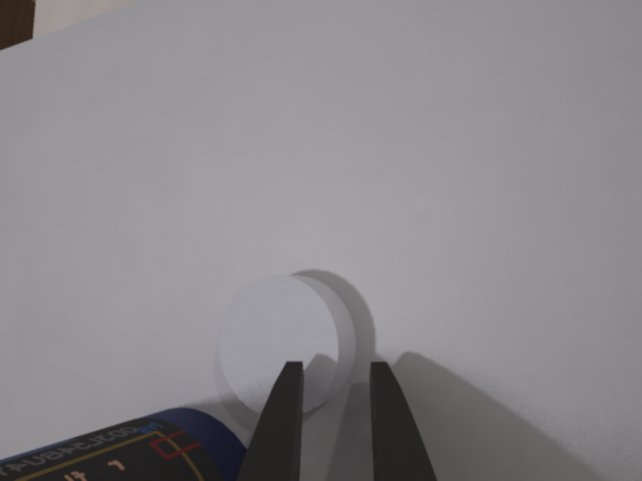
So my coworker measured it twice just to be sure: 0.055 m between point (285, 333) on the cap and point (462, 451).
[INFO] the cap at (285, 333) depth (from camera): 0.13 m.
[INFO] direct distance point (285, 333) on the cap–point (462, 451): 0.055 m.
